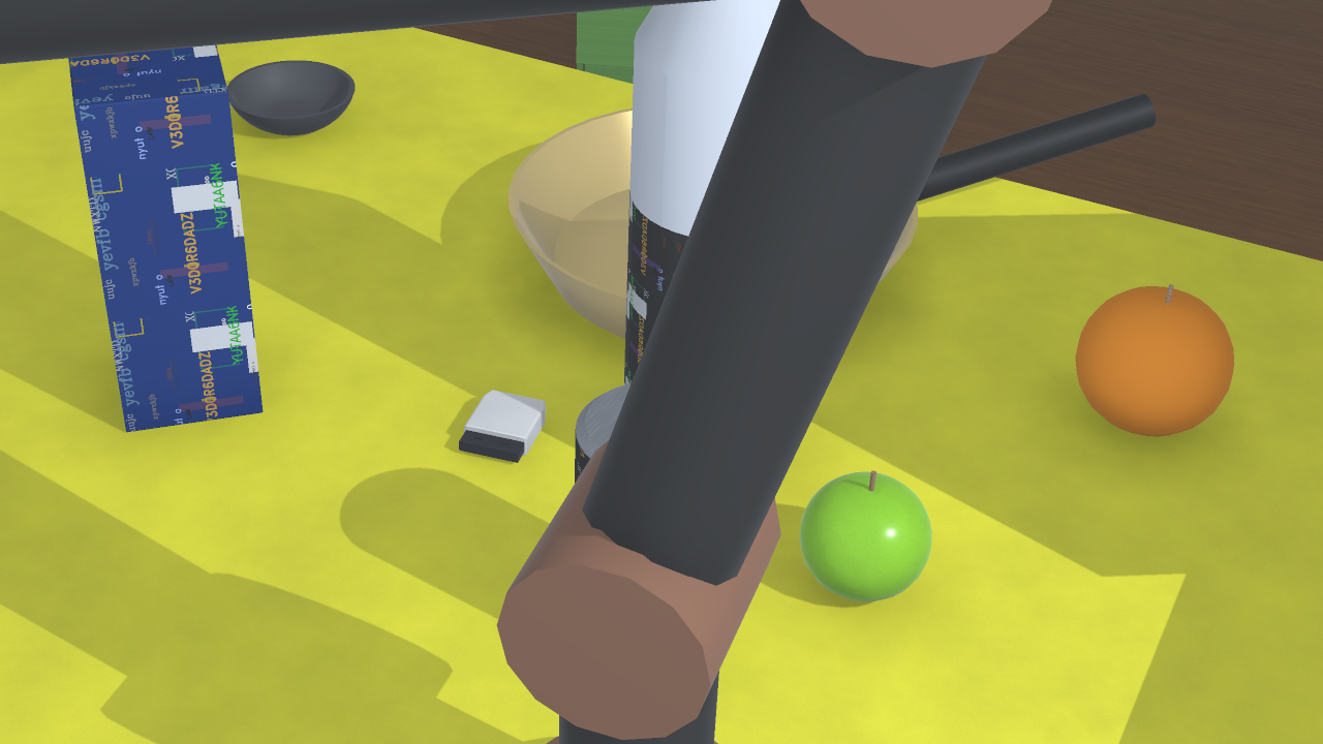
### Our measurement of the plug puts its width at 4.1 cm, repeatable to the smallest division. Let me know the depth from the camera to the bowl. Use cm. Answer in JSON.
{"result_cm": 141.7}

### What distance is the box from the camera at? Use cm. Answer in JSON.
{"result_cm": 102.6}

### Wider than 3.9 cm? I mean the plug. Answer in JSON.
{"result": true}

